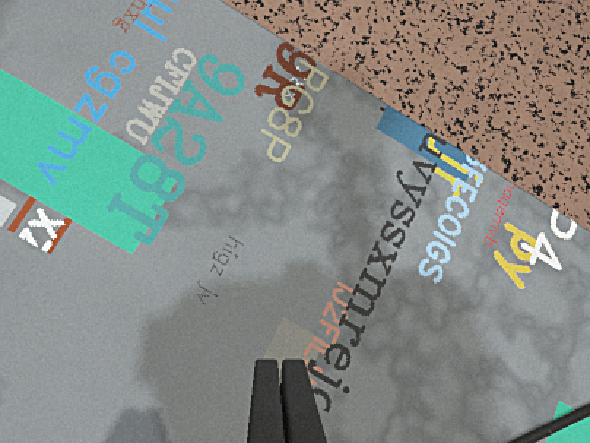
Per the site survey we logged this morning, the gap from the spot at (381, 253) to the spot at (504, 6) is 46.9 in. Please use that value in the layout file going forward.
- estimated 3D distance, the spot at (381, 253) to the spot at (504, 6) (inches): 46.9
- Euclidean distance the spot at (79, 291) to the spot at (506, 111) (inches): 45.4
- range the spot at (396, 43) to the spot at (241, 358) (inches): 42.2
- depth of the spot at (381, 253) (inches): 11.2
